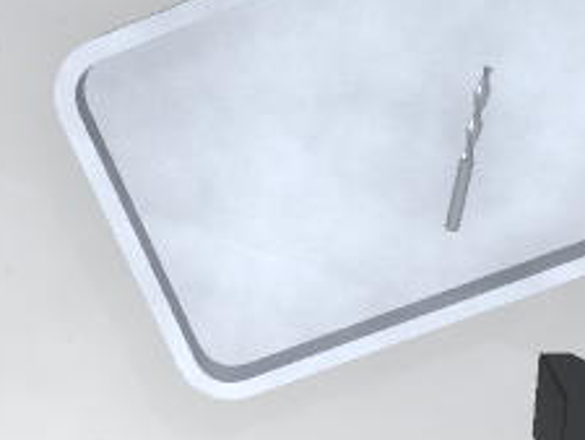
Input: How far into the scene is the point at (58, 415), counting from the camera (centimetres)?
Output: Depth: 33.8 cm.
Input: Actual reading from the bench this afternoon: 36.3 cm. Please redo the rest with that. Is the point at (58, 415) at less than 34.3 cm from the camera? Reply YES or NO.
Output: NO
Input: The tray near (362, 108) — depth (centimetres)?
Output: 32.5 cm.
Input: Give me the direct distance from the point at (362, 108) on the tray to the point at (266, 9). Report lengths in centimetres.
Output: I get 4.7 cm.
